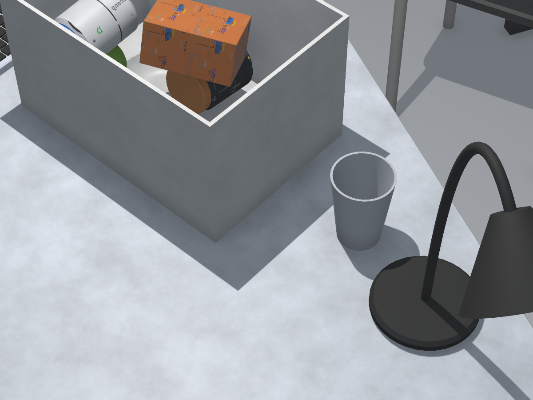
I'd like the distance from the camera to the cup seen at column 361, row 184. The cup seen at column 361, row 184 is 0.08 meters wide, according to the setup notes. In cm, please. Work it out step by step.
True span = 8.0 cm, as given
Opposite edges: (333, 204), (391, 197)
Span in the image = √((391 − 333)² + (204 − 197)²) = 58 px
Focal length ≈ 1270 px
Depth = focal length × true span / span in the image = 1270 × 8.0 / 58 = 175.2 cm
